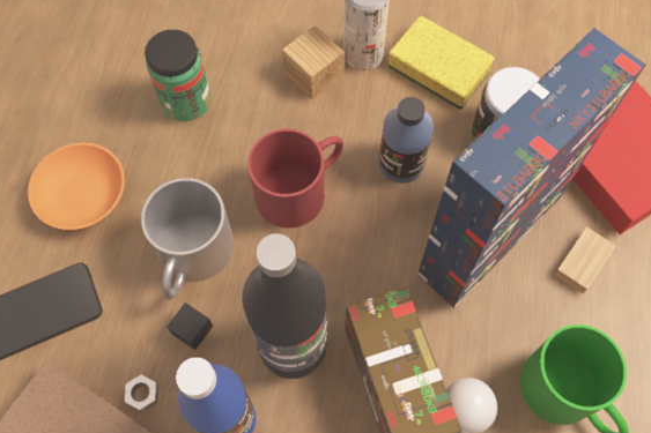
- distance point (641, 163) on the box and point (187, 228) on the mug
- 541 mm
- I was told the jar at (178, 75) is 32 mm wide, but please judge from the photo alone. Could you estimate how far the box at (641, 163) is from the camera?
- 925 mm
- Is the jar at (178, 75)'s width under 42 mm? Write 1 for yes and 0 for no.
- 0
